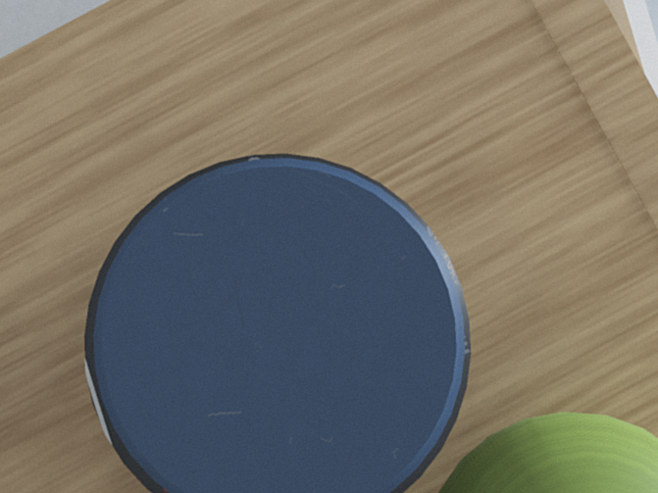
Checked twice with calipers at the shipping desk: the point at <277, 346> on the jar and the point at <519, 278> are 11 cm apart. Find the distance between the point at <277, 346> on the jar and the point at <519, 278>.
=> 11 cm.
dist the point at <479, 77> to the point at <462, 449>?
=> 8.2 cm.
